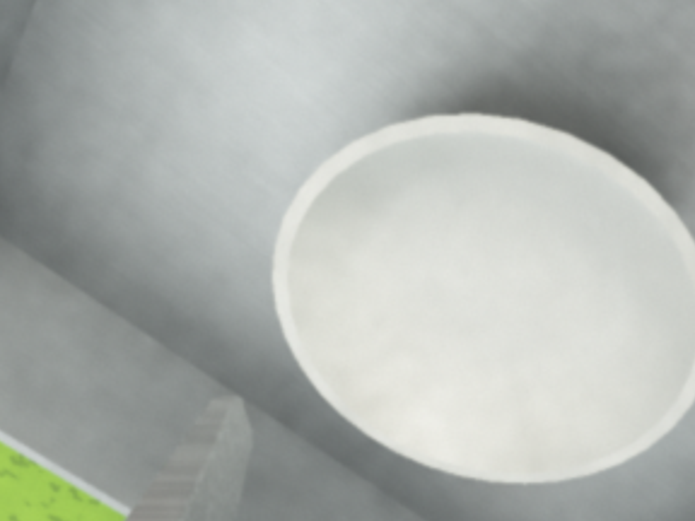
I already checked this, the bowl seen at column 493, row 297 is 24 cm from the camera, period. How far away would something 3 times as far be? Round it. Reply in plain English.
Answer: Going by the figure you gave, it's 72 cm.
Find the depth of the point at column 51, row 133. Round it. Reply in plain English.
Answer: The point at column 51, row 133 has a depth from the camera of 27 cm.
